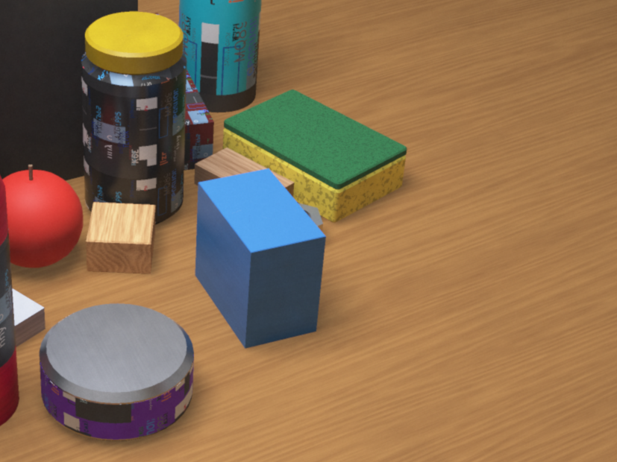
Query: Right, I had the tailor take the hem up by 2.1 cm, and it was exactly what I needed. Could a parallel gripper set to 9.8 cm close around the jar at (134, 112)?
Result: yep
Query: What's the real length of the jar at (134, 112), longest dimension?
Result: 12.1 cm
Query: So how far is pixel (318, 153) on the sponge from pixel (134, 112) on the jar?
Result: 14.5 cm
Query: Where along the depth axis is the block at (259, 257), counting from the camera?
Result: 77.3 cm
